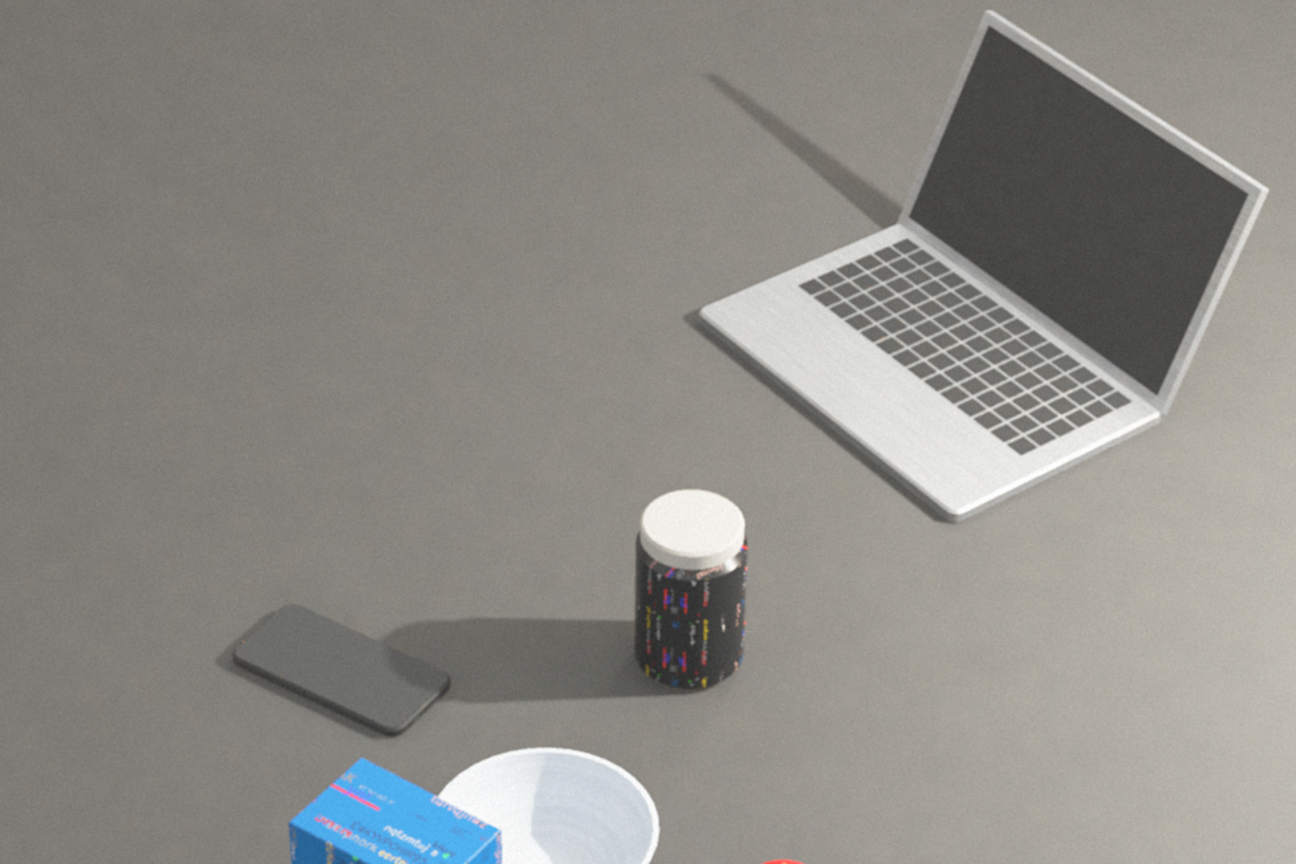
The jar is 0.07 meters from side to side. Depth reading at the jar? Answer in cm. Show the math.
Physical size ≈ 7.0 cm, as given
Endpoints: (636, 588), (745, 590)
Apparent size = √((745 − 636)² + (590 − 588)²) = 109 px
Focal length ≈ 3380 px
Depth = focal length × physical size / apparent size = 3380 × 7.0 / 109 = 217.1 cm
